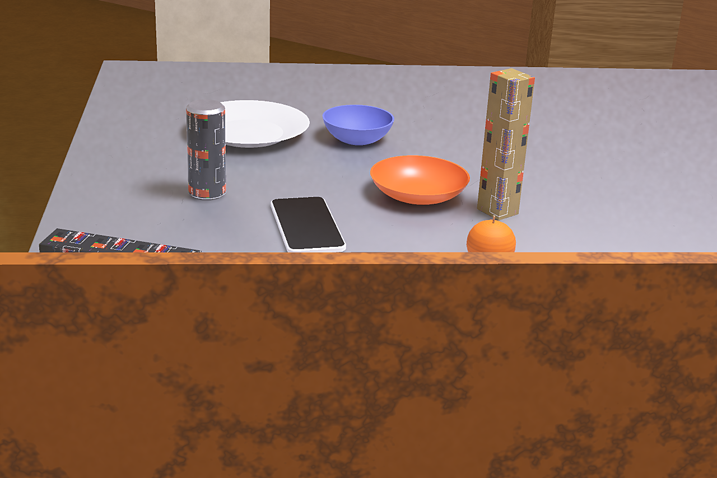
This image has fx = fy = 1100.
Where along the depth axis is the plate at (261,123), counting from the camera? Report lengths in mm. 1815
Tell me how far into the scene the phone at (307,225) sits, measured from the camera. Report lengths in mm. 1472
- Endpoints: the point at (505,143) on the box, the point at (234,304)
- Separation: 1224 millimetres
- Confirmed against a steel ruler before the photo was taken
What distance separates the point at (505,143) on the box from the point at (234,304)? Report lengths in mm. 1224
